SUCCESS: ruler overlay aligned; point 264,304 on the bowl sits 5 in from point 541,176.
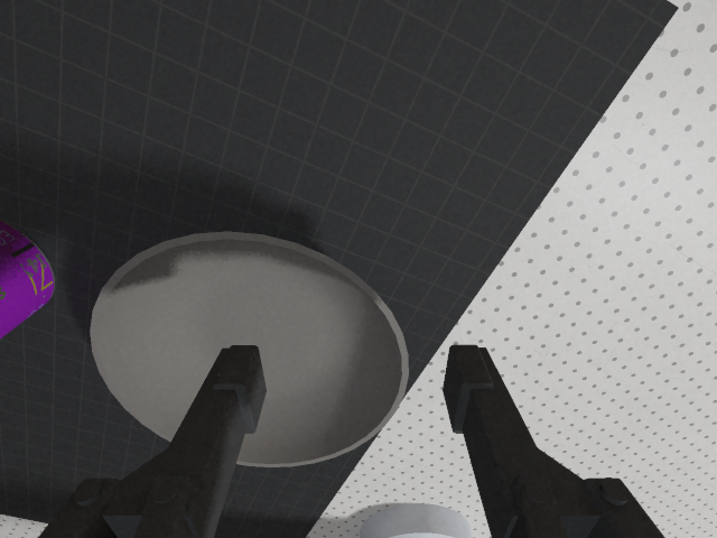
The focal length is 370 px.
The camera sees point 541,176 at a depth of 6 in.
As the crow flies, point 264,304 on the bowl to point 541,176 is 5 in.
